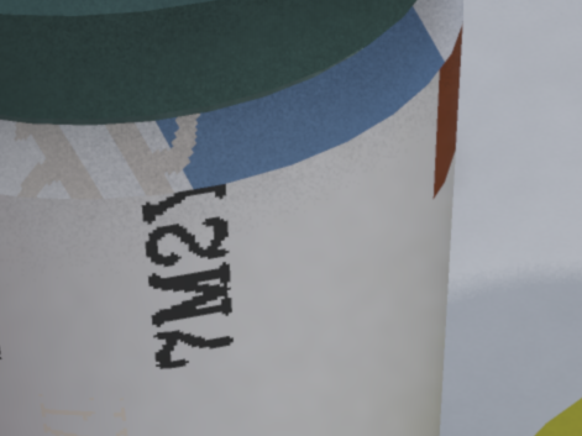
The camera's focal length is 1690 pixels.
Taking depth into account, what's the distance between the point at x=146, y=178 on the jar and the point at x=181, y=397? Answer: 2.7 cm
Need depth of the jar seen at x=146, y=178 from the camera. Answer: 16 cm
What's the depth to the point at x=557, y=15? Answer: 36.7 cm
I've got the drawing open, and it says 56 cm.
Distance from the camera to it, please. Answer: 56 cm
